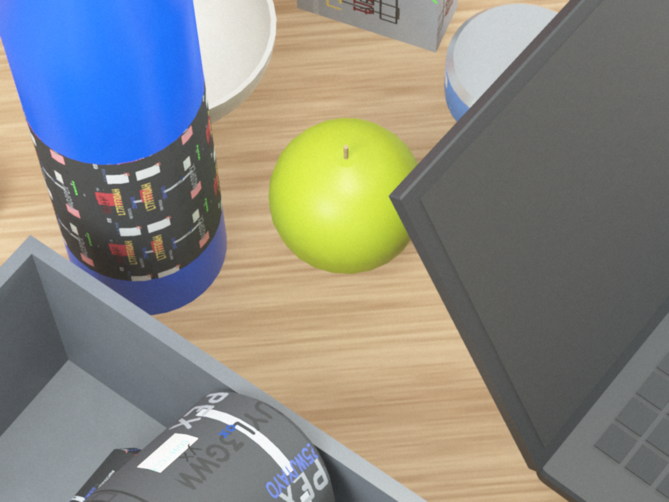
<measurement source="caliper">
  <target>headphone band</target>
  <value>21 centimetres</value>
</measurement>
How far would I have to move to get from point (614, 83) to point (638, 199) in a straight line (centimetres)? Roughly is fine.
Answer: Approx. 7 centimetres.
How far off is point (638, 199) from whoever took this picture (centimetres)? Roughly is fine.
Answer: Approx. 88 centimetres.
